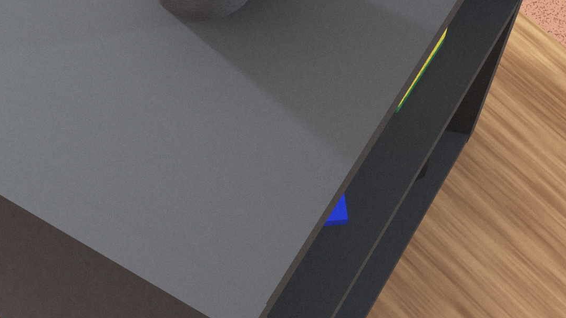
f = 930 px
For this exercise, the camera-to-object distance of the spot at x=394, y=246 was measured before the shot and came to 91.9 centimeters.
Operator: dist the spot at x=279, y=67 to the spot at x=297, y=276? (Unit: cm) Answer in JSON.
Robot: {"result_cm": 23.2}
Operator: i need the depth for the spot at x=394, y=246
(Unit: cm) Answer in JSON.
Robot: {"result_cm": 91.9}
